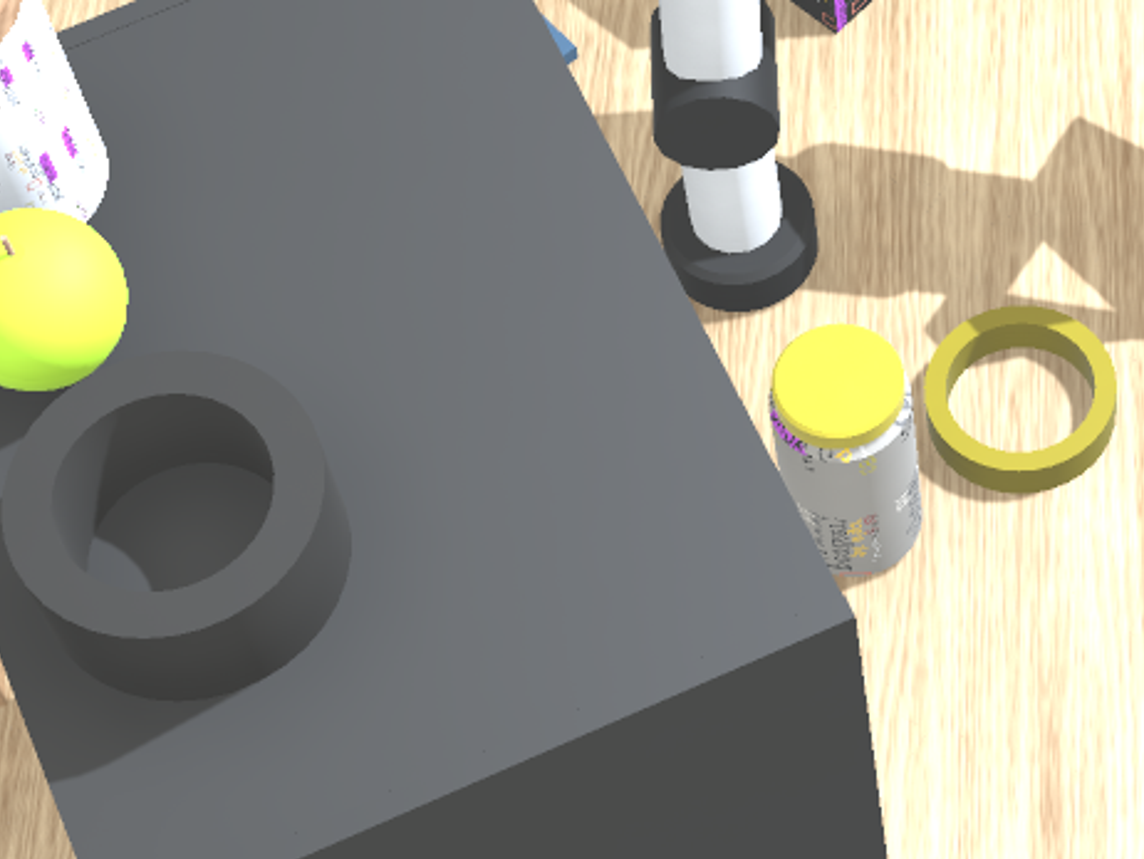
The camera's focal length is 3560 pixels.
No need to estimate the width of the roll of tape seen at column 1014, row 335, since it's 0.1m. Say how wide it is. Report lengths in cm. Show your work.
Real size ≈ 10.0 cm, as given
No estimate is needed, so the answer is 10.0 cm.
